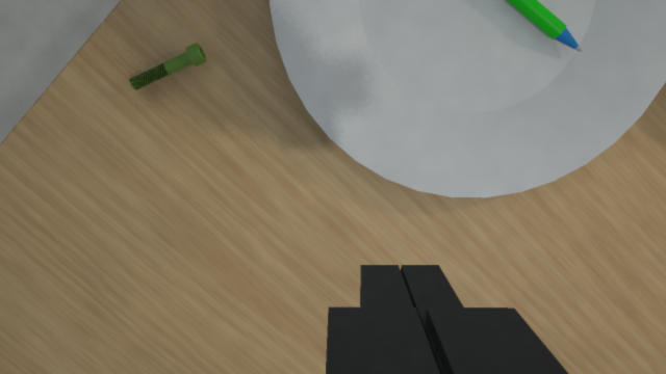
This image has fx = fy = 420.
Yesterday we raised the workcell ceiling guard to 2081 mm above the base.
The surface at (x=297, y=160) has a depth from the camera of 277 mm.
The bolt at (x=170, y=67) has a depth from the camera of 257 mm.
